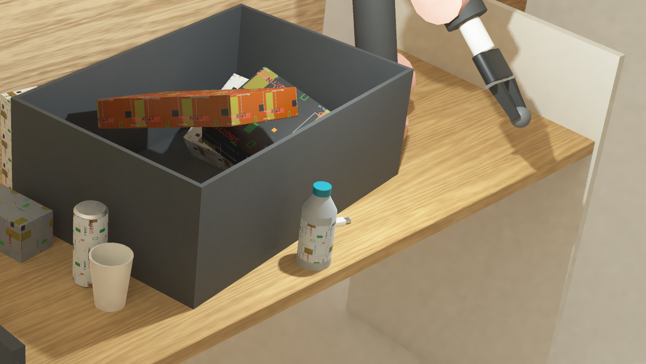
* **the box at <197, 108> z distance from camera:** 6.8 ft.
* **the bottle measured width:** 0.2 ft.
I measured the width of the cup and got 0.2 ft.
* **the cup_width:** 0.2 ft.
